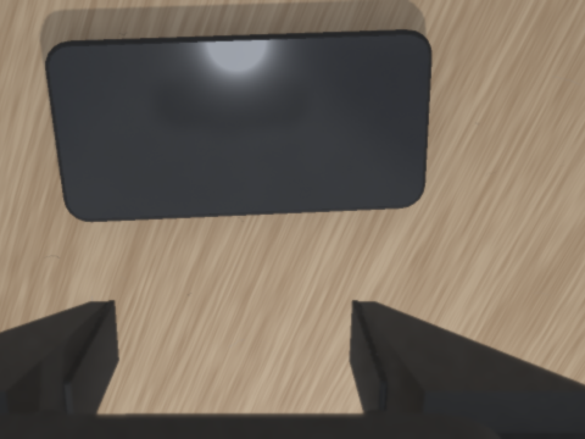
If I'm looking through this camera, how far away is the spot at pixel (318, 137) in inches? Its depth is about 10 inches.
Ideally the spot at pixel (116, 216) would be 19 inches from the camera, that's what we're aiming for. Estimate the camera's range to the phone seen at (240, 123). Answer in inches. I'd say 9 inches.
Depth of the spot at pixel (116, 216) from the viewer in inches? The camera is 10 inches from the spot at pixel (116, 216).
